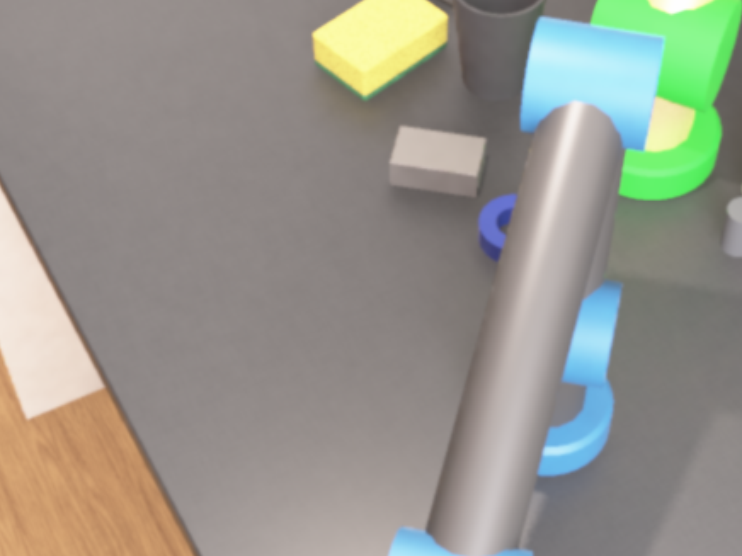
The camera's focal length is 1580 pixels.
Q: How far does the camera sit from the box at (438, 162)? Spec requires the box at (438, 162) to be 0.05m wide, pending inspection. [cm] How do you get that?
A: True size ≈ 4.8 cm
Endpoints: (433, 189), (441, 133)
Size in the image = √((441 - 433)² + (189 - 133)²) = 57 px
Distance = focal length · true size / size in the image = 1580 · 4.8 / 57 = 133.1 cm
